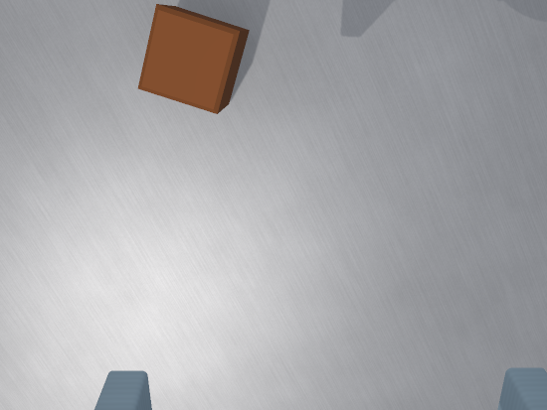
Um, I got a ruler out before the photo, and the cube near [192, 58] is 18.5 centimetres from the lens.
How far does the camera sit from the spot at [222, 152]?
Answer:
22.3 centimetres
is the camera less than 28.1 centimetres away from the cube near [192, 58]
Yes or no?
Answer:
yes
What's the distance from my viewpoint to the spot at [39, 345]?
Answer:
25.8 centimetres
